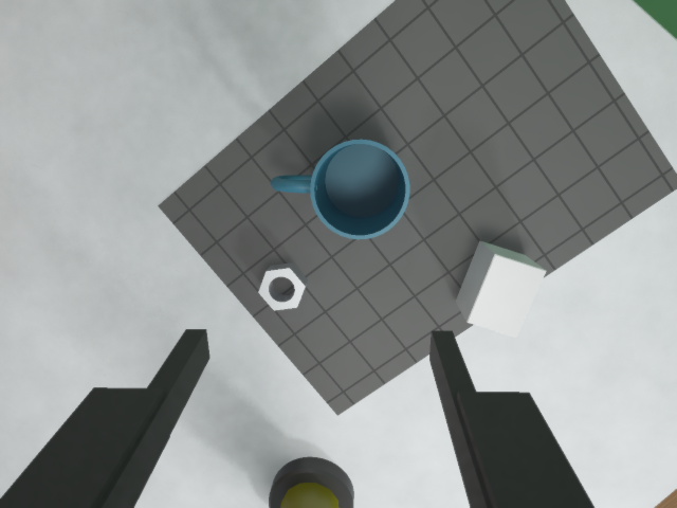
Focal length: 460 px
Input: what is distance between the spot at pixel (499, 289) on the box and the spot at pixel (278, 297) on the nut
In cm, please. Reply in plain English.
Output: Straight-line distance, the spot at pixel (499, 289) on the box to the spot at pixel (278, 297) on the nut: 19.9 cm.
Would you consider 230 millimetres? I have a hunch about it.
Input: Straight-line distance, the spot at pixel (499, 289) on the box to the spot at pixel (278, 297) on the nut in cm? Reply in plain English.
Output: The distance from the spot at pixel (499, 289) on the box to the spot at pixel (278, 297) on the nut is 19.9 cm.
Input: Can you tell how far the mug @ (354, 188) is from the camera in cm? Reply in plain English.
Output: The range from the camera to the mug @ (354, 188) is 41.8 cm.
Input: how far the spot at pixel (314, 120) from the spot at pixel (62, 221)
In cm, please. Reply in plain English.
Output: From the spot at pixel (314, 120) to the spot at pixel (62, 221) it is 26.4 cm.
